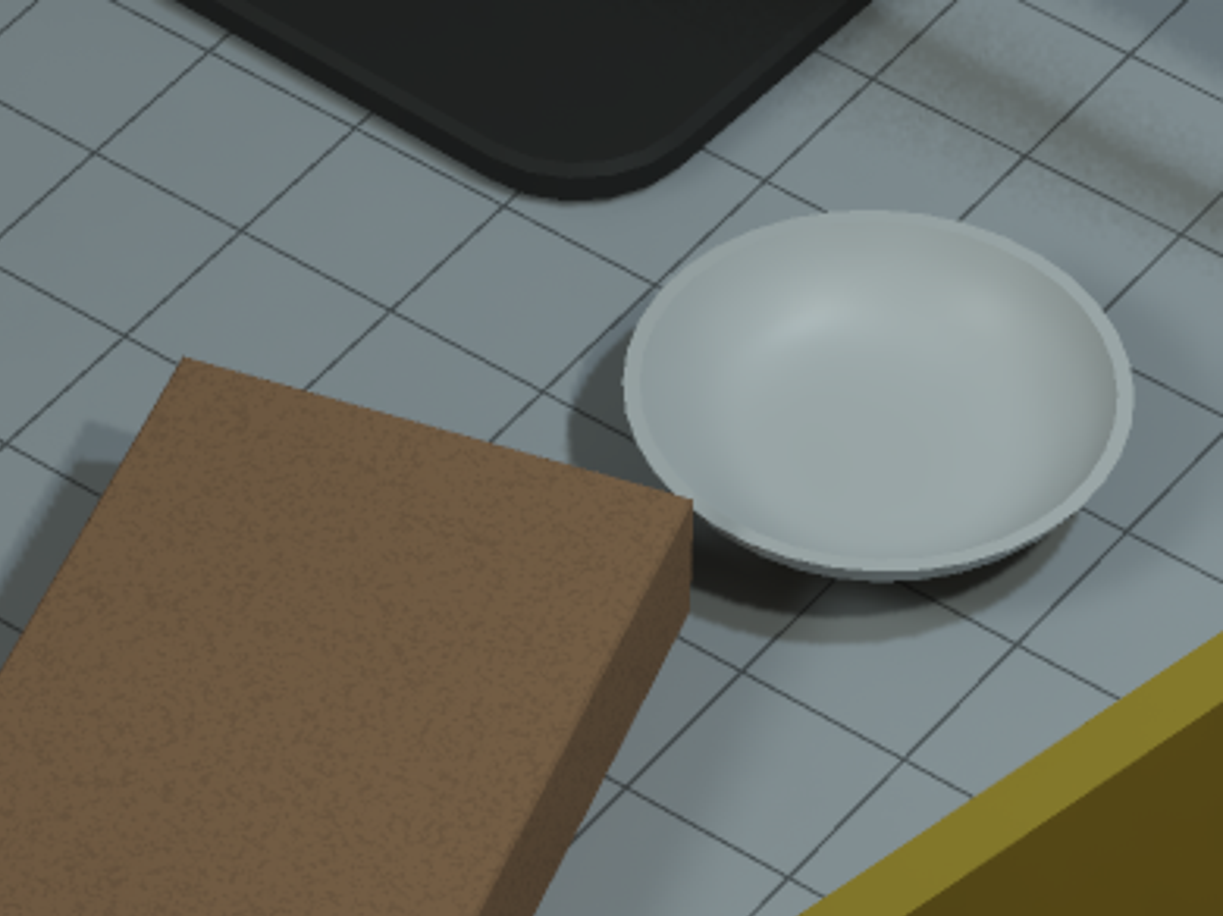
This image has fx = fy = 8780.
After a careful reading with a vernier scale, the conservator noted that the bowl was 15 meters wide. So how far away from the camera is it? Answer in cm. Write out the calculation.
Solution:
15 meters can't be right, so I'll go by the picture.
Real span ≈ 9.2 cm
Edges: (625, 395), (1133, 395)
Span in pixels = 1133 − 625 = 508 px
Distance from the camera = focal length × real span ÷ span in pixels = 8780 × 9.2 ÷ 508 = 159.0 cm
